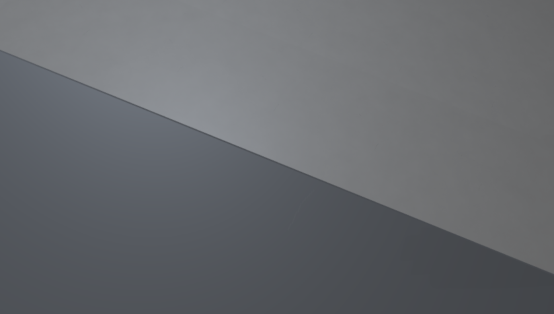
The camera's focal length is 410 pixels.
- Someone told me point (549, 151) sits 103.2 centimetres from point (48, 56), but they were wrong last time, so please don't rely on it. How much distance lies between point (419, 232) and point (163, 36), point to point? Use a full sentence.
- In the real scene, point (419, 232) and point (163, 36) are separated by 110.3 centimetres, point to point.
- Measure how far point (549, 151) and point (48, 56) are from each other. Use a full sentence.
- Taking depth into account, point (549, 151) and point (48, 56) are 141.8 centimetres apart.
